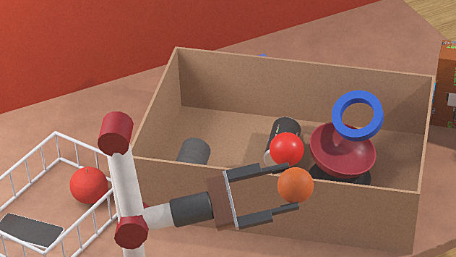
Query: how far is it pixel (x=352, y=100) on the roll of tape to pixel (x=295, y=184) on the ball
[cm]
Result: 52 centimetres
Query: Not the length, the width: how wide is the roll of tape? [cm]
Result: 11 centimetres
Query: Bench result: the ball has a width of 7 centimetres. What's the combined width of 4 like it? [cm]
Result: 28 centimetres
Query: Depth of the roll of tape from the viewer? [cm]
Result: 260 centimetres
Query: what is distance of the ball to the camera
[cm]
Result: 210 centimetres
